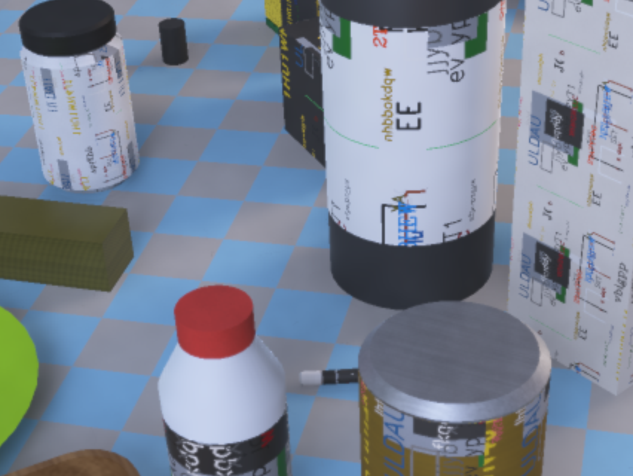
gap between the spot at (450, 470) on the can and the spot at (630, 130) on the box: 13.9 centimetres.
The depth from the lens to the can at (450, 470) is 32.7 centimetres.
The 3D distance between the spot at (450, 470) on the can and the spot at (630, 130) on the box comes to 13.9 centimetres.
